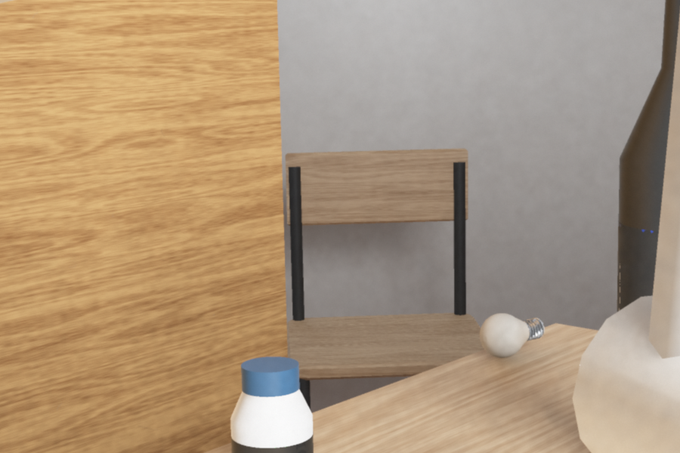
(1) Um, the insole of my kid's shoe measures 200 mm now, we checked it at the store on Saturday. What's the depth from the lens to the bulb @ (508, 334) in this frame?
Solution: 974 mm from the camera.
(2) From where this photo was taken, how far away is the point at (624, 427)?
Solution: About 472 mm.
